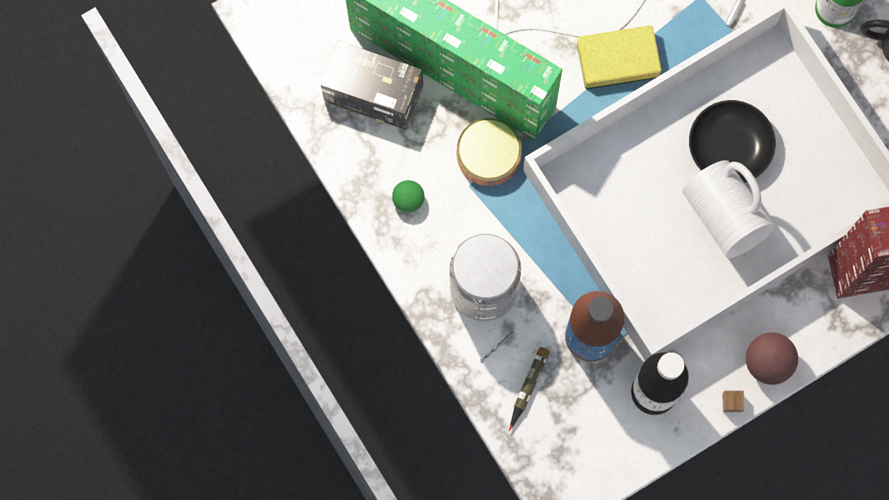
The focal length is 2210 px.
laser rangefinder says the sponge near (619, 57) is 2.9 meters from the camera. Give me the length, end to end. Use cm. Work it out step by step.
Depth = 290.0 cm (given)
Edges: (580, 63), (657, 51)
Apparent size = sqrt((657 - 580)^2 + (63 - 51)^2) = 78 px
Actual size = depth * apparent size / focal length = 290.0 * 78 / 2210 = 10.2 cm
